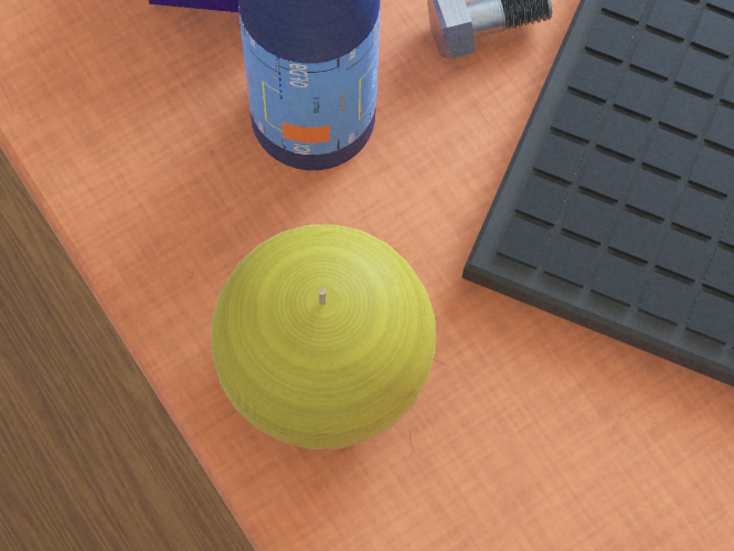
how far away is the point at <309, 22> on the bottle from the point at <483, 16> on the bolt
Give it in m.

Roughly 0.128 meters

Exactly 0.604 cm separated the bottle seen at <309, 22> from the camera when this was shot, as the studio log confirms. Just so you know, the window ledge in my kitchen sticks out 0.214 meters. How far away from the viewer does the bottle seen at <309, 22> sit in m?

I think there's been a mix-up: it looks like 0.604 meters, not 0.604 cm.

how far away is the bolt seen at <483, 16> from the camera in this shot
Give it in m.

Roughly 0.713 meters

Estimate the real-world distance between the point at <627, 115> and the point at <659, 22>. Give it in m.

Roughly 0.042 meters

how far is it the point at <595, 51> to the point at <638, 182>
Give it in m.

Roughly 0.059 meters

